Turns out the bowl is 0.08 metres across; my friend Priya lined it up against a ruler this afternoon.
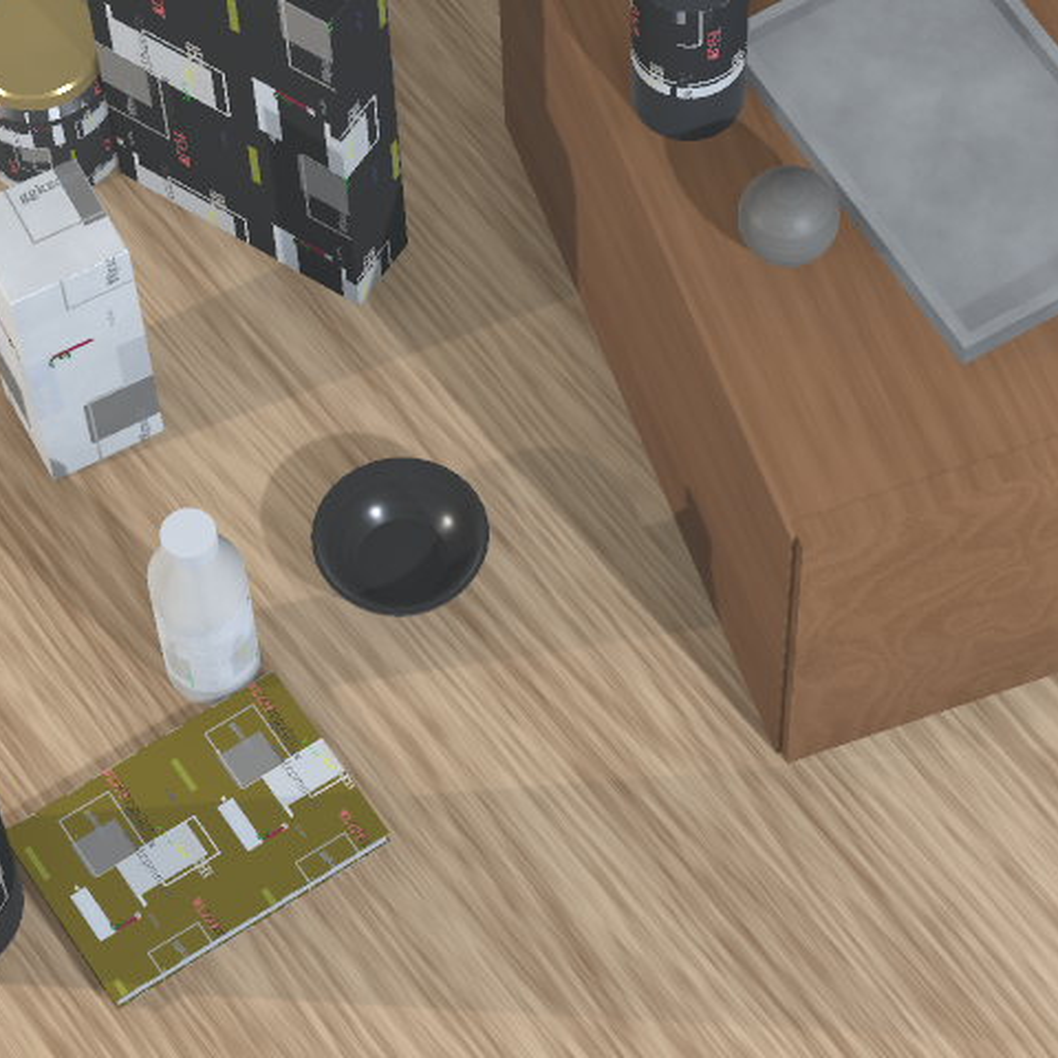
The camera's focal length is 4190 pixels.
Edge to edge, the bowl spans 0.08 metres.
